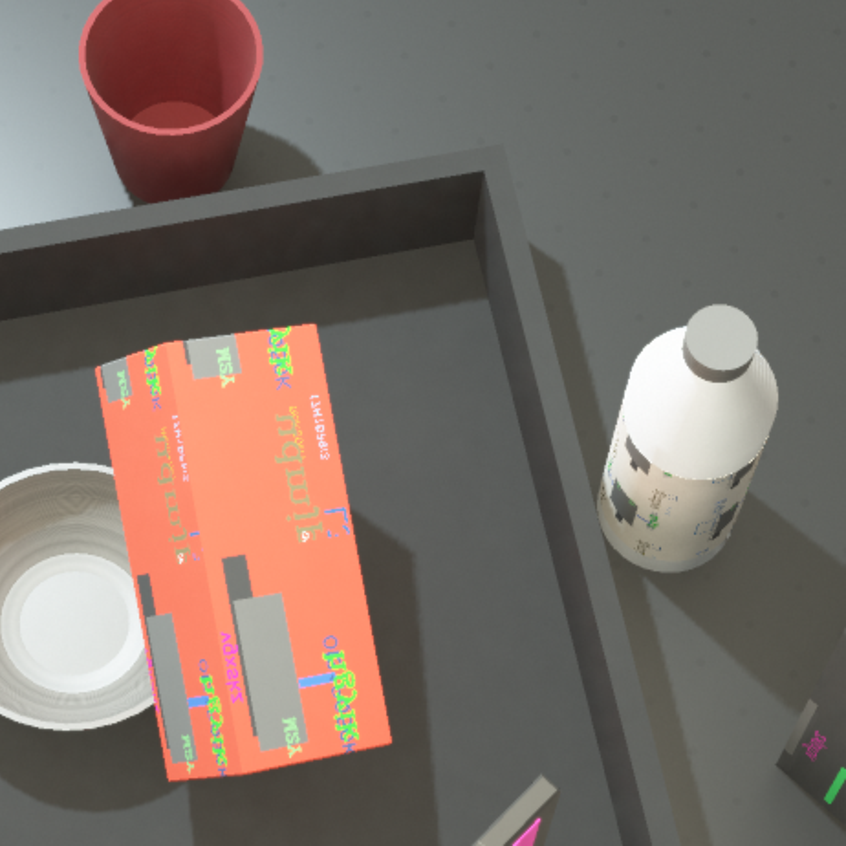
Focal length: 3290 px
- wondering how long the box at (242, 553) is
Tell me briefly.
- 19 centimeters or so.
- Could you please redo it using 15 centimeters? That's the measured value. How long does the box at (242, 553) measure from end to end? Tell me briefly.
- I'll go with the given 15 centimeters.
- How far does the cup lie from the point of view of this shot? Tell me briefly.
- It's 130 centimeters away.
